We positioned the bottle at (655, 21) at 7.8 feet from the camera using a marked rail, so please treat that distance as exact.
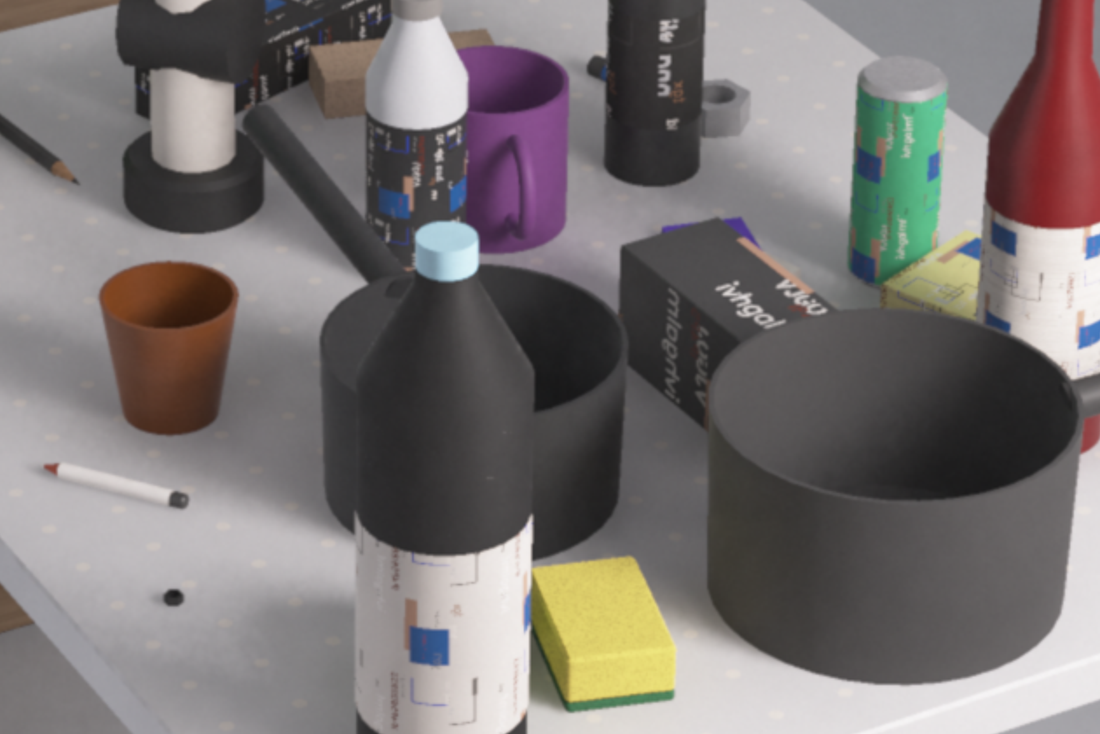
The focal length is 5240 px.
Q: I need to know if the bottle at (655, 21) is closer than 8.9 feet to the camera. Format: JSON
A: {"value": true}
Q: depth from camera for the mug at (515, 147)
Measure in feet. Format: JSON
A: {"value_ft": 7.6}
